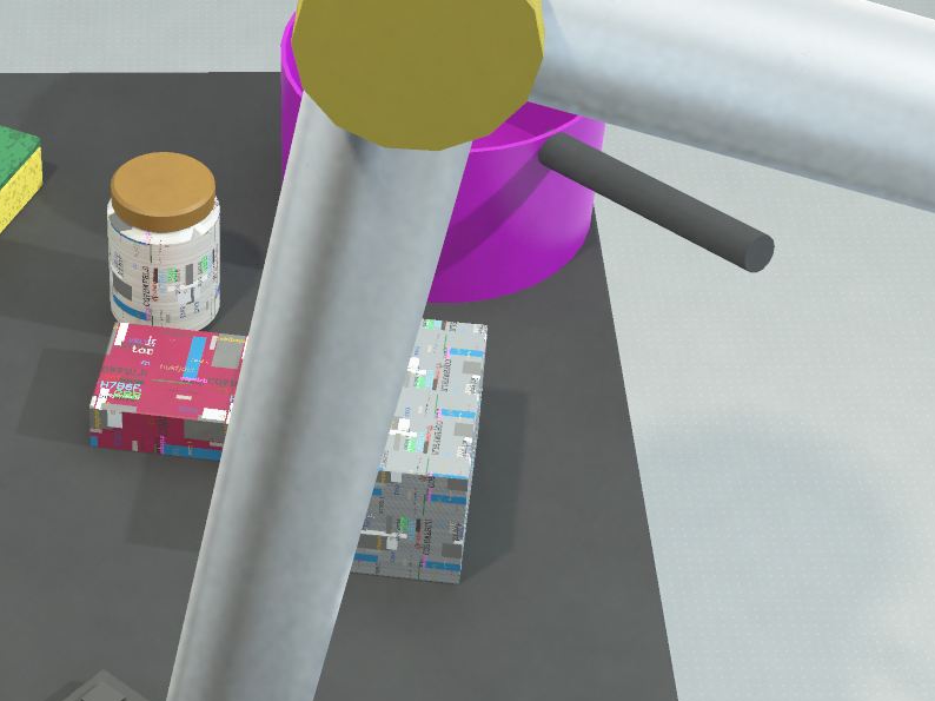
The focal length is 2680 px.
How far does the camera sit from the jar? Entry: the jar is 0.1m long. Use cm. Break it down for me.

Physical size: about 10.0 cm (given)
Edges: (163, 152), (163, 326)
Apparent size = 326 - 152 = 174 px
Depth = focal length * physical size / apparent size = 2680 * 10.0 / 174 = 154.0 cm
